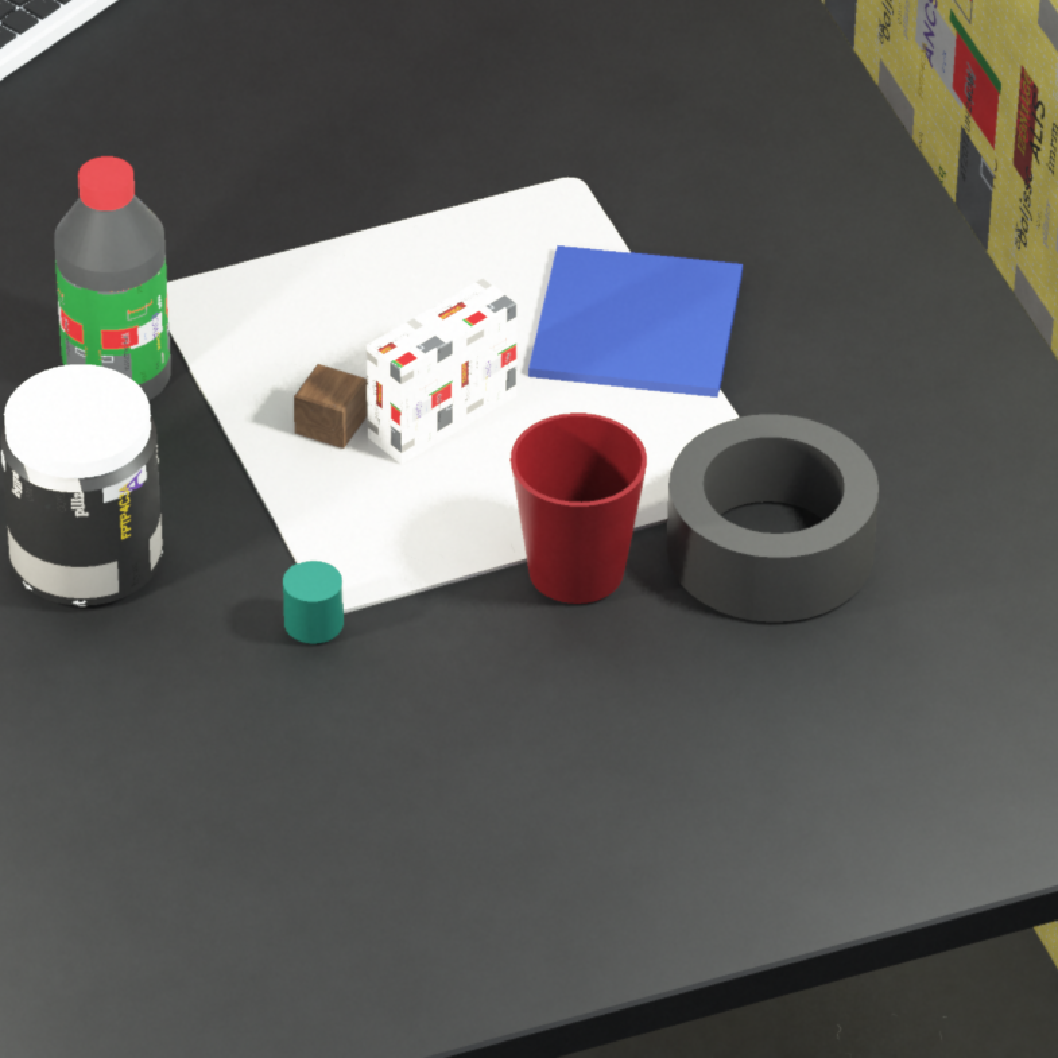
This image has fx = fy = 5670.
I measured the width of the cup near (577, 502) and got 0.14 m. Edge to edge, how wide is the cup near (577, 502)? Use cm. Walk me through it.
Real size ≈ 14.0 cm (from the question)
Answer: 14.0 cm
